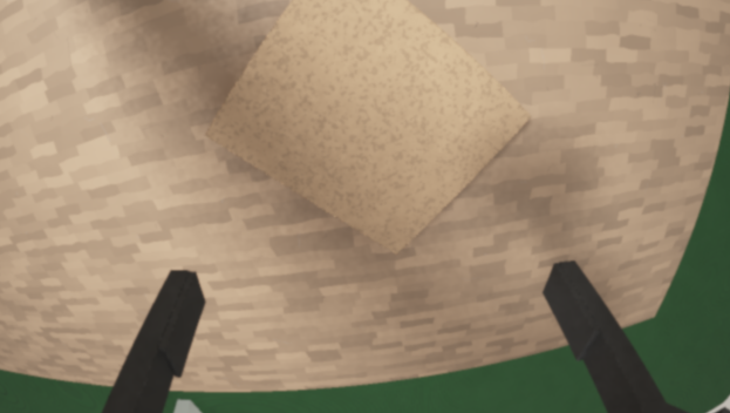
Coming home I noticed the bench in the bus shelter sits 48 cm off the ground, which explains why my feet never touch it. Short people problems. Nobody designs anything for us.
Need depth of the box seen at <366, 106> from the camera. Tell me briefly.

Somewhere near 23.1 cm.

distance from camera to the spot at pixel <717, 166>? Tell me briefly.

Around 112.1 cm.

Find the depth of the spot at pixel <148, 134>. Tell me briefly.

That's 25.7 cm.

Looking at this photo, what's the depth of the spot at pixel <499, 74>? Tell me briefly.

I'd estimate 25.1 cm.

